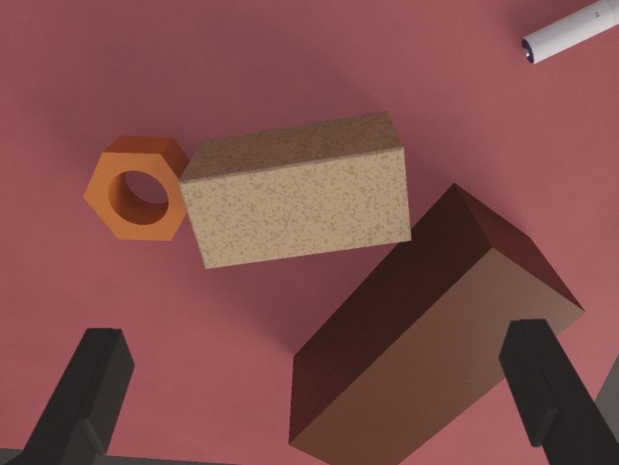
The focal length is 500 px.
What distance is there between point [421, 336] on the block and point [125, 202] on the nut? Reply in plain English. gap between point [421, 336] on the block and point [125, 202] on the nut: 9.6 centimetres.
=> Straight line: 9.6 centimetres.
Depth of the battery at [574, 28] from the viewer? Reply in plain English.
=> 12.8 centimetres from the camera.
